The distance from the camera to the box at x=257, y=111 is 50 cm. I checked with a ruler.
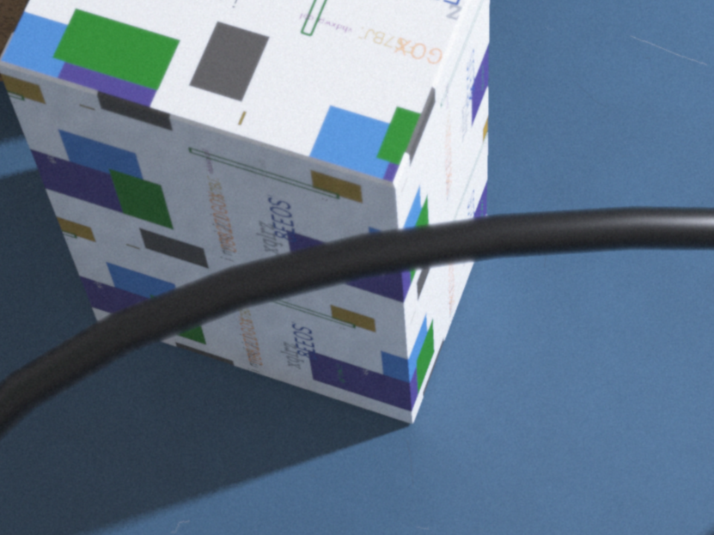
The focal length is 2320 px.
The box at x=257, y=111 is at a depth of 50 cm.
